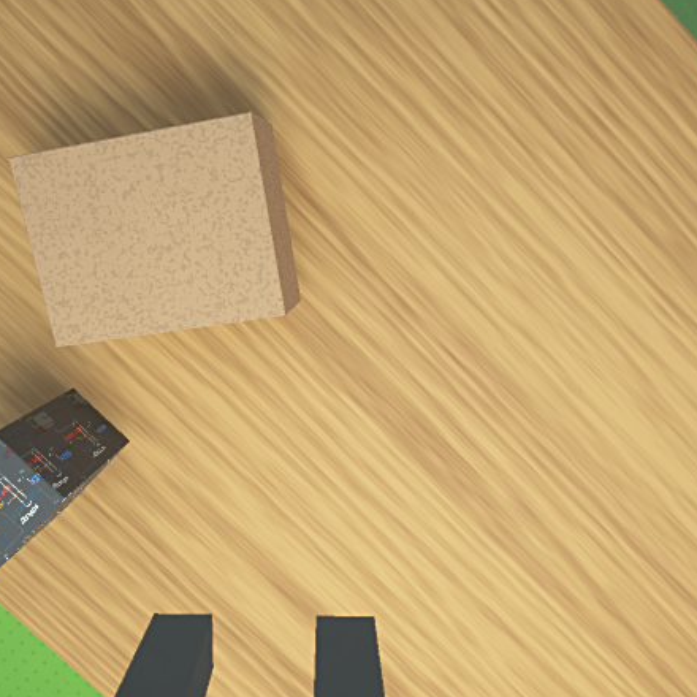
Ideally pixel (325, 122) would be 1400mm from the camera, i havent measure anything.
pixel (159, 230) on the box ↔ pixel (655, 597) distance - 401mm.
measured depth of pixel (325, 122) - 408mm.
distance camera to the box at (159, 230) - 369mm.
